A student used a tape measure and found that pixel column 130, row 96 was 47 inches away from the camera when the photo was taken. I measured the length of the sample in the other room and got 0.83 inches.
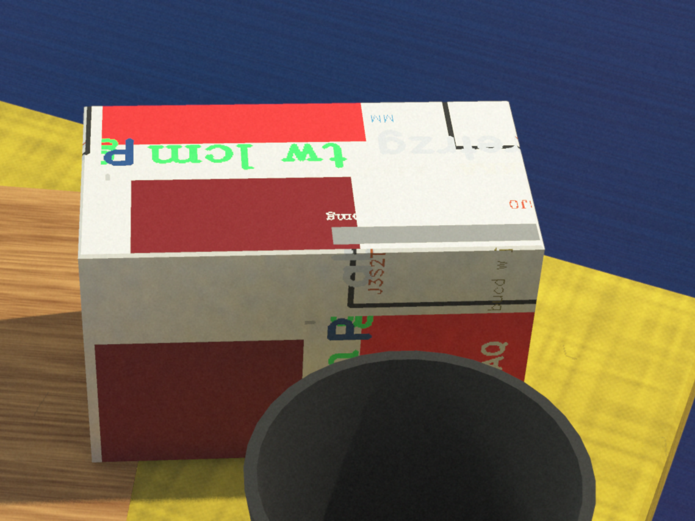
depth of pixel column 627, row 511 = 24 inches.
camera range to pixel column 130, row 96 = 47 inches.
